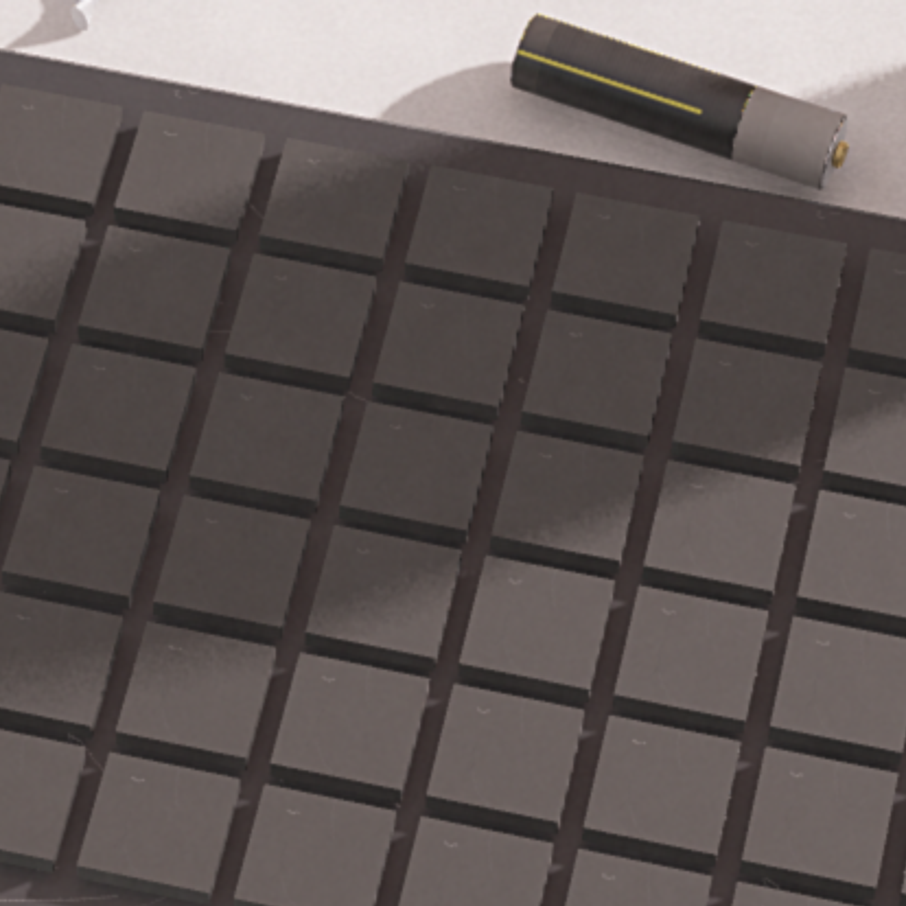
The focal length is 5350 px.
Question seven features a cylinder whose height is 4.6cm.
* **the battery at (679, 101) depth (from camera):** 70.2cm.
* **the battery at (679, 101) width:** 1cm.
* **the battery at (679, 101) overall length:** 4.5cm.
